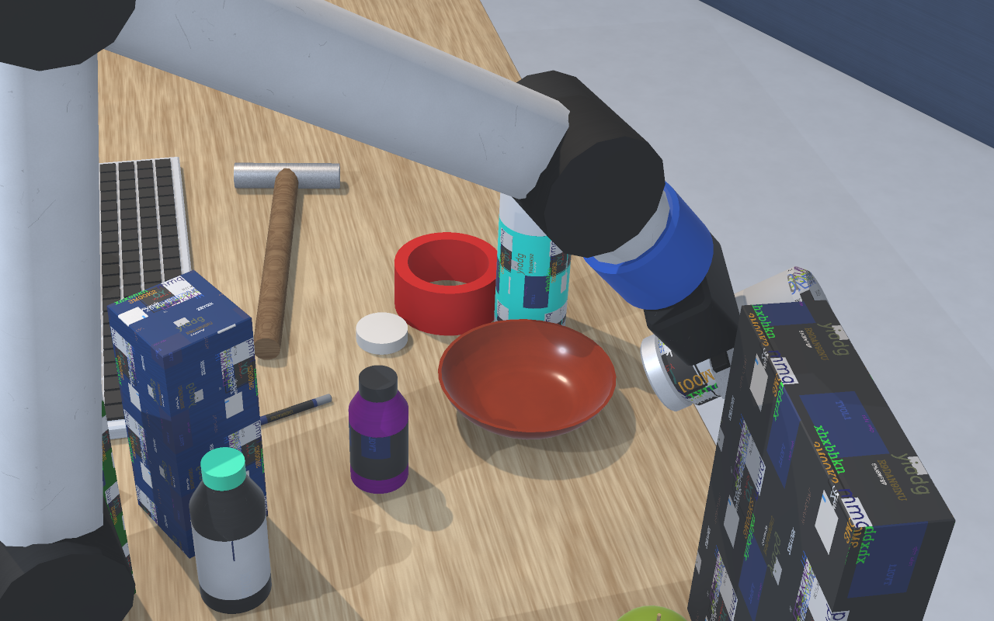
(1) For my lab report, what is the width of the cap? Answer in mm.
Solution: About 46 millimeters
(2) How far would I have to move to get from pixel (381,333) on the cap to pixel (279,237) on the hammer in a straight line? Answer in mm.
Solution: About 171 millimeters
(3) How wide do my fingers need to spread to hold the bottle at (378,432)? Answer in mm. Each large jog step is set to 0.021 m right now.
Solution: About 46 millimeters
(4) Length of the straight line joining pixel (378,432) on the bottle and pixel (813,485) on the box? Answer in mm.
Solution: About 411 millimeters
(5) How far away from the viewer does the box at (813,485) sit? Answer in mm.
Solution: About 766 millimeters
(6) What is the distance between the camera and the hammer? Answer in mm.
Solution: About 1362 millimeters
